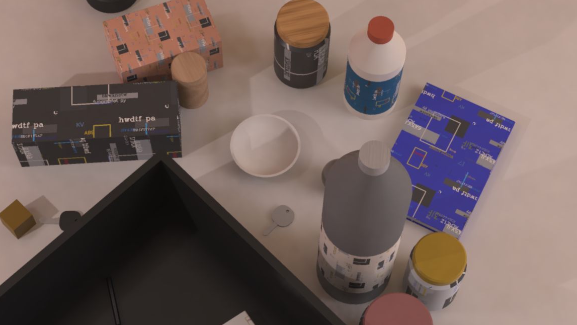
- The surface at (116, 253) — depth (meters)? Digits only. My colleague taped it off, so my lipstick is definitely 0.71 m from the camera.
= 1.42
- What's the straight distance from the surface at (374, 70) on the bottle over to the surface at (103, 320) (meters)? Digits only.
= 0.43
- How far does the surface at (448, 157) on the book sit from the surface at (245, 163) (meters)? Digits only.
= 0.25
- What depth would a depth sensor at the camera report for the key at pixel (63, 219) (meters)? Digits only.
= 1.44
